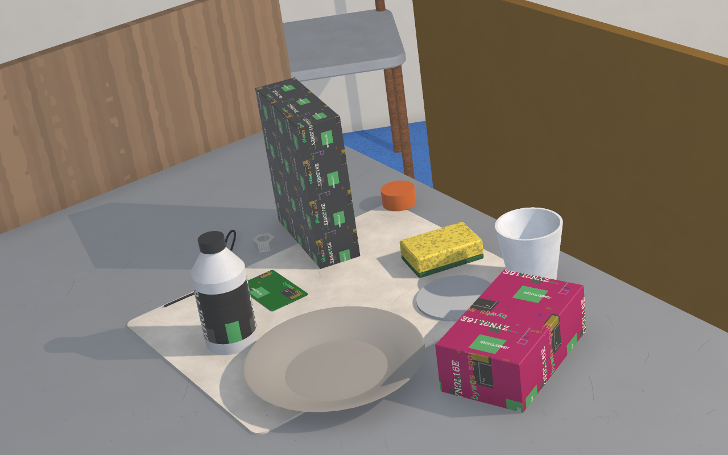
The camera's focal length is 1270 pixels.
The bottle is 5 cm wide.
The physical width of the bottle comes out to 5 cm.
